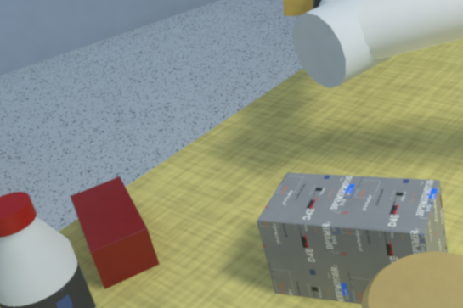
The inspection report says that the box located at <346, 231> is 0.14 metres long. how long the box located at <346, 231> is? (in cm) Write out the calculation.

Real size ≈ 14.0 cm (from the question)
There's nothing to calculate: the length is 14.0 cm.
